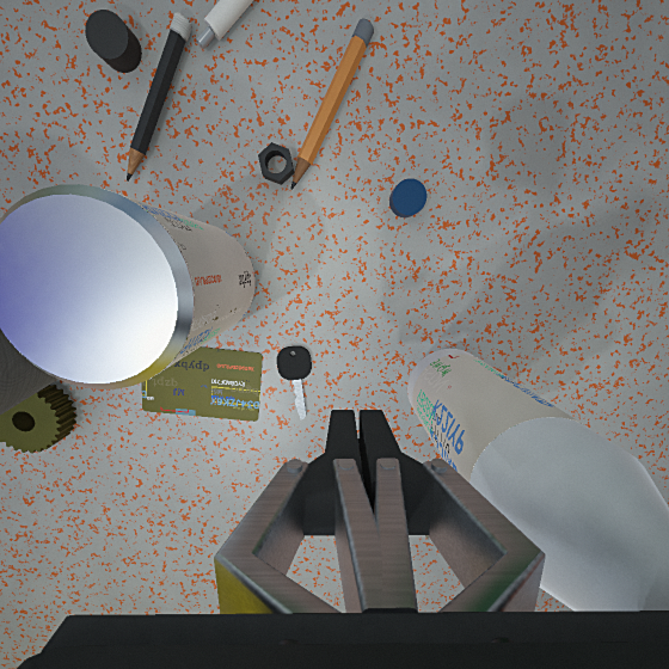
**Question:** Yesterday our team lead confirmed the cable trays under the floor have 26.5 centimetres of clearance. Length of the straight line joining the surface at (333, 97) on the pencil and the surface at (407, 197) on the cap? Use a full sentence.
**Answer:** A string stretched from the surface at (333, 97) on the pencil to the surface at (407, 197) on the cap would measure 7.2 centimetres.

